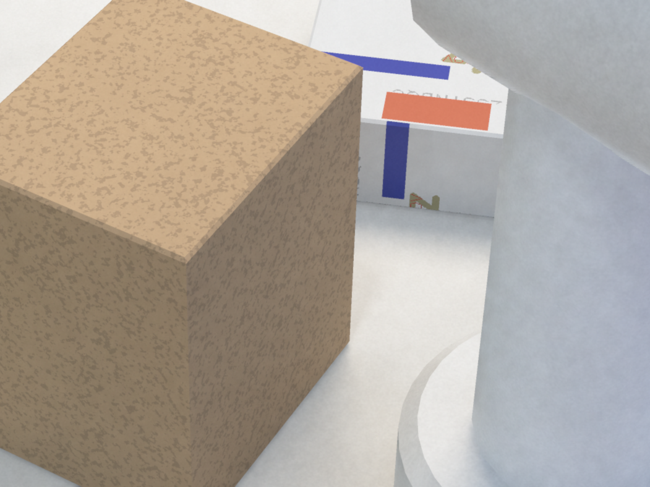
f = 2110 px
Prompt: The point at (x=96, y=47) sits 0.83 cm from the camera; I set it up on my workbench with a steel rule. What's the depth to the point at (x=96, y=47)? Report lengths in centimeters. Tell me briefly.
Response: I think there's been a mix-up: it looks like 46.7 cm, not 0.83 cm.

